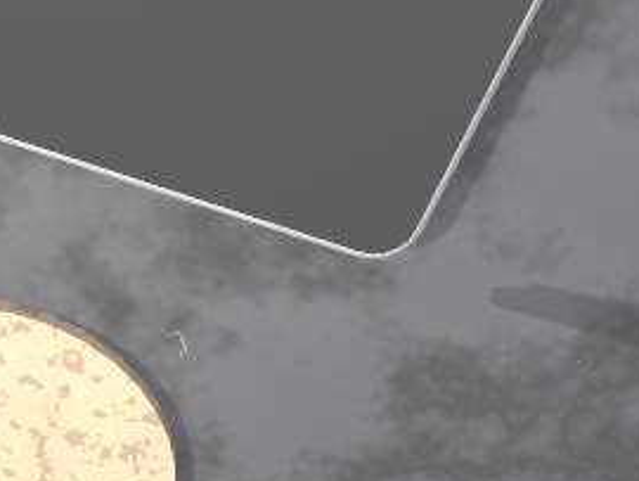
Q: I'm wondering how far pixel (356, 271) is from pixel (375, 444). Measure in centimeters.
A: 4.6
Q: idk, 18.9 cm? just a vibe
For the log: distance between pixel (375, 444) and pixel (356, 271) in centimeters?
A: 4.6
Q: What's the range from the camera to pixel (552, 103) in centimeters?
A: 23.7
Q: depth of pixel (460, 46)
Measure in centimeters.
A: 22.1
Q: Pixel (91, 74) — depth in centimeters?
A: 21.8
